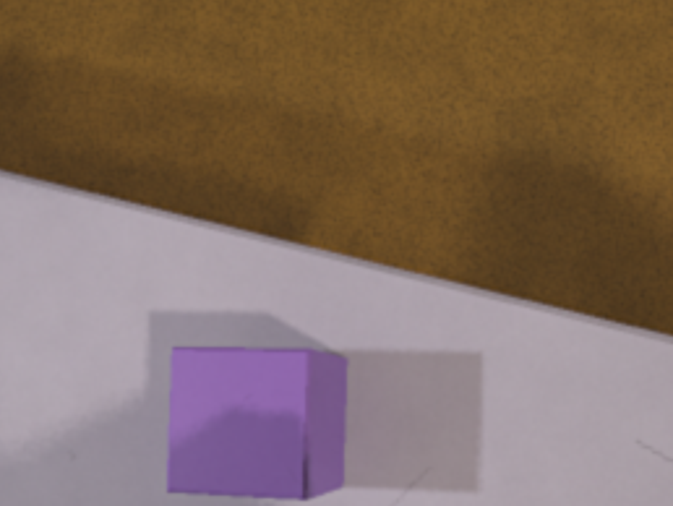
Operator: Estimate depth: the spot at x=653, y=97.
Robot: 932 millimeters
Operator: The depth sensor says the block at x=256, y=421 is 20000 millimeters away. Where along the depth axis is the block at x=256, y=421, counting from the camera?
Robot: 20000 millimeters can't be right. It looks like about 175 millimeters.
